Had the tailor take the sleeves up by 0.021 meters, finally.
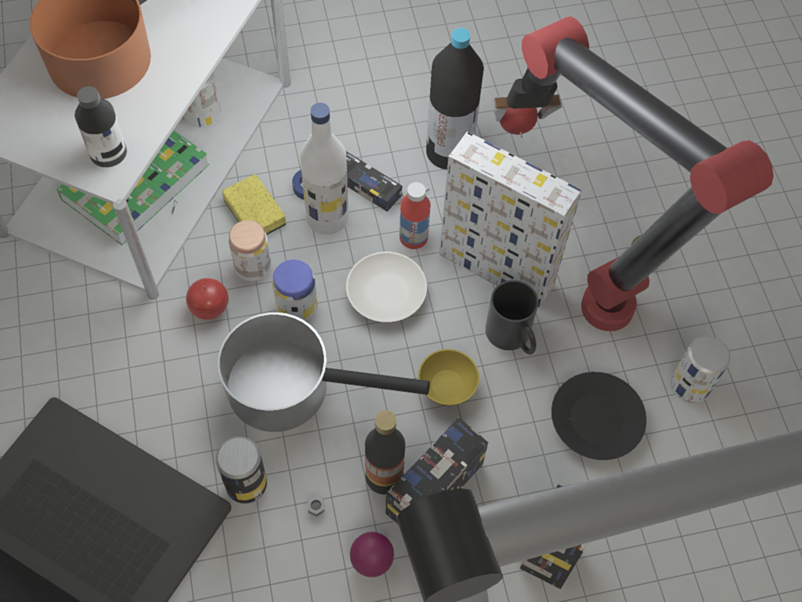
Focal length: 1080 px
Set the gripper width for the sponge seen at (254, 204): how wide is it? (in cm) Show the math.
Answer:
Depth ≈ 191.7 cm
Opposite edges: (237, 219), (270, 195)
Span in the image = √((270 - 237)² + (219 - 195)²) = 41 px
Physical span = depth × span in the image / focal length = 191.7 × 41 / 1080 = 7.3 cm
